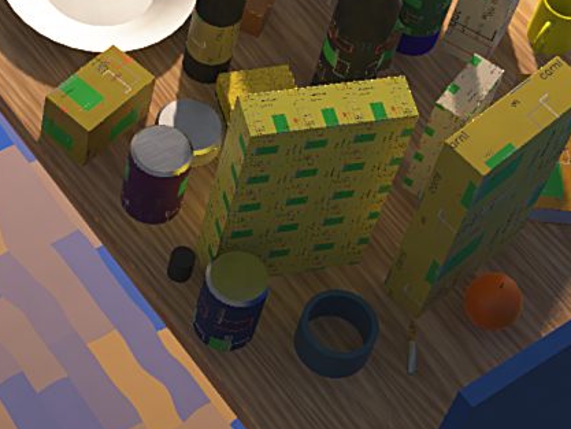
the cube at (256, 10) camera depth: 2.48 m
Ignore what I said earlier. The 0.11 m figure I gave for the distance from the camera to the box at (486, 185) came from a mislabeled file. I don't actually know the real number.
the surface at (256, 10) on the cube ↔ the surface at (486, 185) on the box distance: 0.51 m
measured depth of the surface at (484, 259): 2.37 m
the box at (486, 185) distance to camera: 2.11 m
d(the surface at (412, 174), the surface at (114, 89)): 0.38 m
